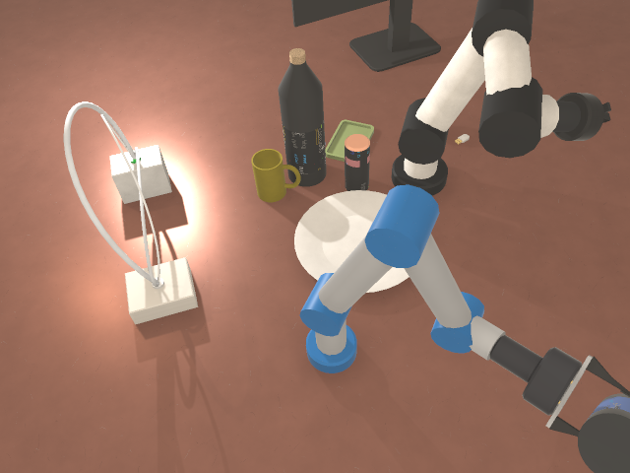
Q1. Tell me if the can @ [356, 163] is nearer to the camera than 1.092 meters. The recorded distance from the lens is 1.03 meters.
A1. yes

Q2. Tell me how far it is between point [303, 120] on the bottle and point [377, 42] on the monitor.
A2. 0.543 meters

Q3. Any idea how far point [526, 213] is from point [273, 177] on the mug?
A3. 0.477 meters

